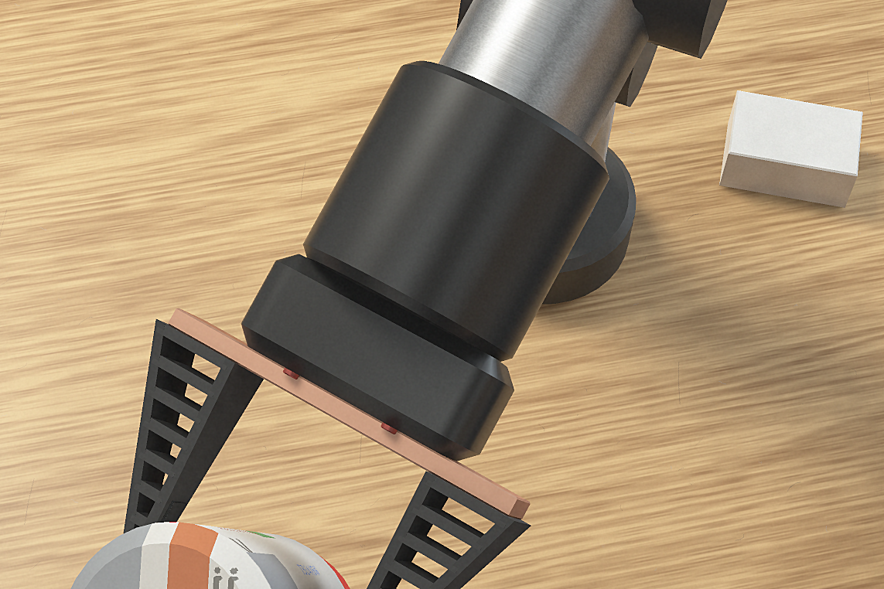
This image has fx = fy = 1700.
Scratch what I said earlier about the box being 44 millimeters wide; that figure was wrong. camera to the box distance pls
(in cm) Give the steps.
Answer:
Real size ≈ 6.5 cm
Endpoints: (726, 137), (858, 160)
Apparent size = √((858 - 726)² + (160 - 137)²) = 134 px
Depth = focal length · real size / apparent size = 1700 · 6.5 / 134 = 82.5 cm
